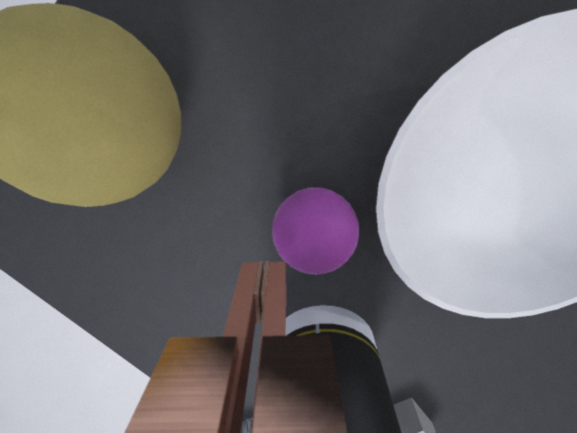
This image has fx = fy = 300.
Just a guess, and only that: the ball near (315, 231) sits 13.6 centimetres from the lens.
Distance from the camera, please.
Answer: About 12.1 centimetres.
